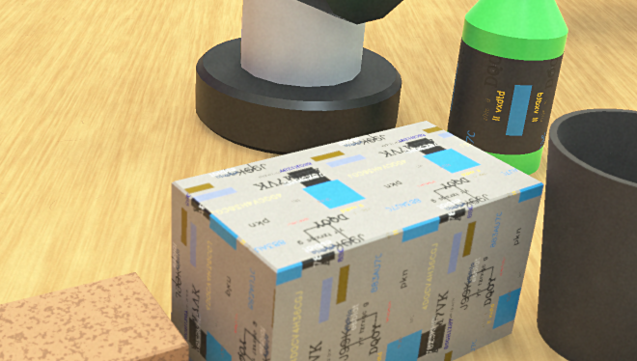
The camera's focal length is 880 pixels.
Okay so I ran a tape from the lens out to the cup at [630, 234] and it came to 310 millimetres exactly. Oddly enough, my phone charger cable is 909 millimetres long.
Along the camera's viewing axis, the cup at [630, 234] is 310 millimetres out.
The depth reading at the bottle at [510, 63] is 468 millimetres.
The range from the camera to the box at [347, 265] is 284 millimetres.
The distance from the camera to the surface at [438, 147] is 355 millimetres.
